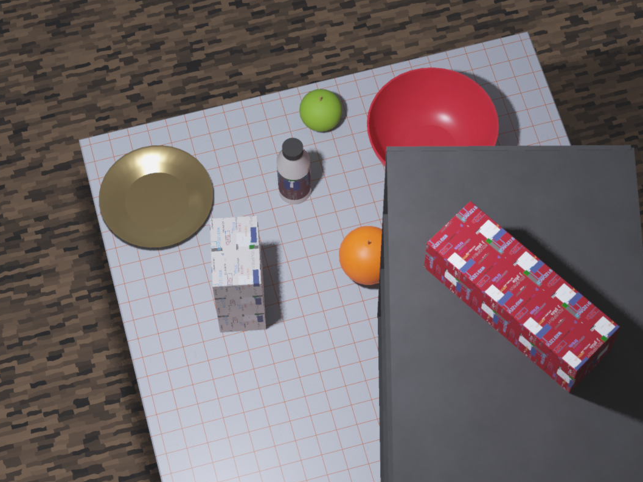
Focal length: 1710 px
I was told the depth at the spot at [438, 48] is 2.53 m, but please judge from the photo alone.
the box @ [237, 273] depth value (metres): 2.27
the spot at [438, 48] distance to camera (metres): 3.34
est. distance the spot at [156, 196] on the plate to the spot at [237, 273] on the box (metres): 0.29
